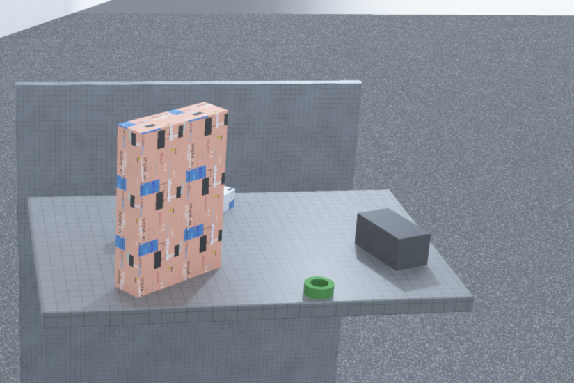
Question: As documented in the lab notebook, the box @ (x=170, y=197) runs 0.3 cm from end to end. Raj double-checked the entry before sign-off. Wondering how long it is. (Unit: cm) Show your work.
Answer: 0.3 cm can't be right, so I'll go by the picture.
Distance from the camera ≈ 228.3 cm
Edge pixels: (167, 286), (173, 110)
Span in the image = √((173 − 167)² + (286 − 110)²) = 176 px
Focal length ≈ 1360 px
Actual span = distance from the camera × span in the image ÷ focal length = 228.3 × 176 ÷ 1360 = 29.5 cm
